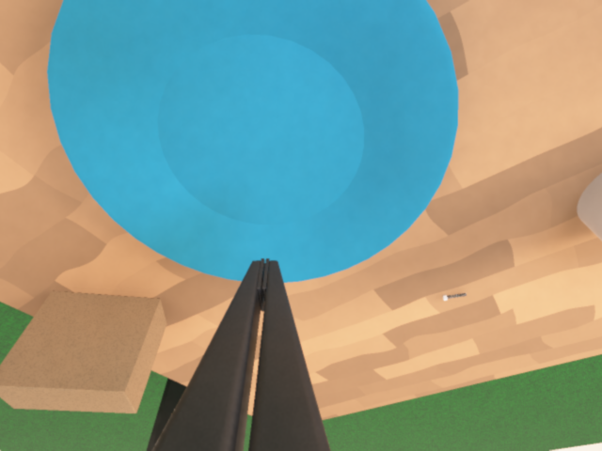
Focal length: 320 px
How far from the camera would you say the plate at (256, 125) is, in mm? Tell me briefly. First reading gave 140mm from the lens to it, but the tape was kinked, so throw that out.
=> The distance between the lens and the plate at (256, 125) is 184mm.
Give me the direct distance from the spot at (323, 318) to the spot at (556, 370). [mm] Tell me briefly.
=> The 3D distance between the spot at (323, 318) and the spot at (556, 370) comes to 2512mm.
